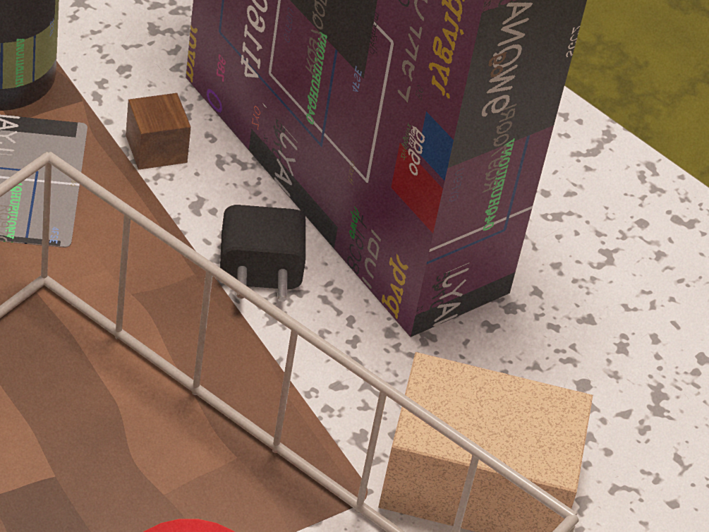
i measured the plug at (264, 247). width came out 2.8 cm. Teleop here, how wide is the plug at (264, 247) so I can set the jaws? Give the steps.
Physical size = 2.8 cm (given)
Answer: 2.8 cm
